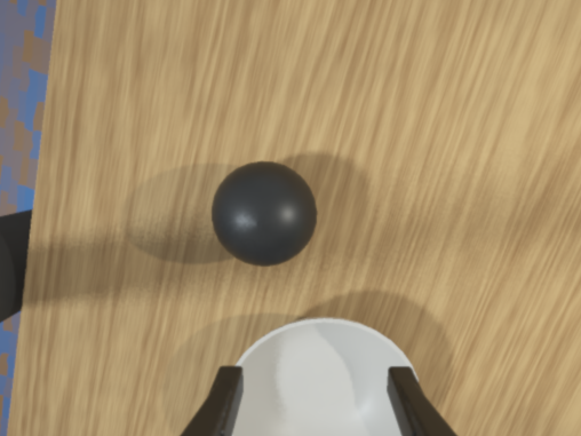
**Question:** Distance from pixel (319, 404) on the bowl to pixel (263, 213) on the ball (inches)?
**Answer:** 7.8

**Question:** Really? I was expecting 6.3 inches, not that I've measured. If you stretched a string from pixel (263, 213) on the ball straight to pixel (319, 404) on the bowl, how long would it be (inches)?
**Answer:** 7.8

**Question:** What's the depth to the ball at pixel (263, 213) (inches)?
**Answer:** 8.7

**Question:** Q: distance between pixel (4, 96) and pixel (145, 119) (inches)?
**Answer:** 46.7

